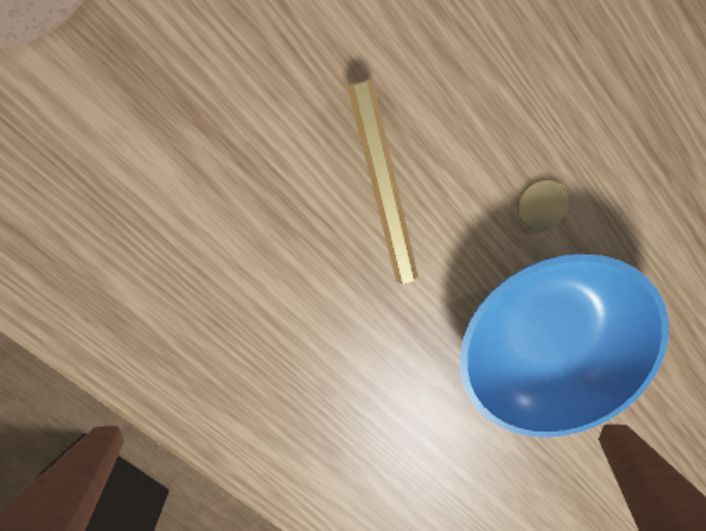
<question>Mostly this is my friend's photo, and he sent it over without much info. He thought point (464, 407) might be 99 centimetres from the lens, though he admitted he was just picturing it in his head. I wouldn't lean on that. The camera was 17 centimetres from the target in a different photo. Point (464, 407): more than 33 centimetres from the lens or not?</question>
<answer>No.</answer>
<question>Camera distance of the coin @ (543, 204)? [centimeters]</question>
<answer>21 centimetres.</answer>
